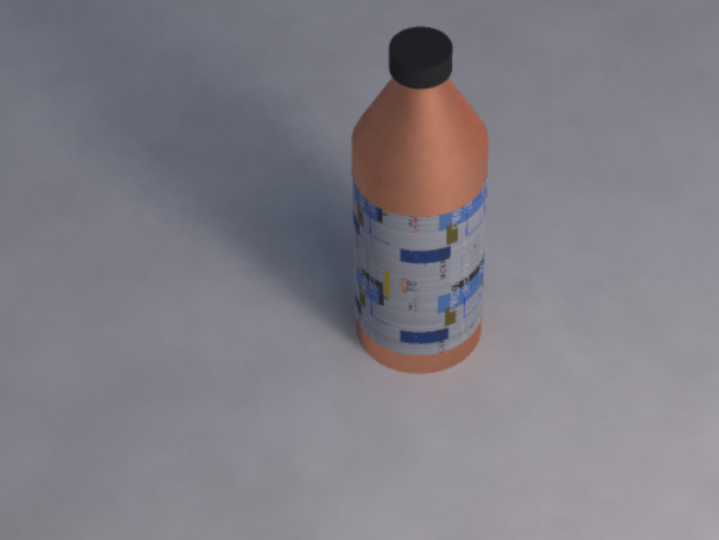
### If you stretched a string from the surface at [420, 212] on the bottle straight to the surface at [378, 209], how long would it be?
Approximately 2.2 cm.

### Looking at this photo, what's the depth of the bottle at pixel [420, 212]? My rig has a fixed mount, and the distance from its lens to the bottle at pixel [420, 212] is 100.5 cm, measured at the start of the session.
100.5 cm.

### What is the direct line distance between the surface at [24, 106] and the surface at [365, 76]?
Approximately 20.6 cm.

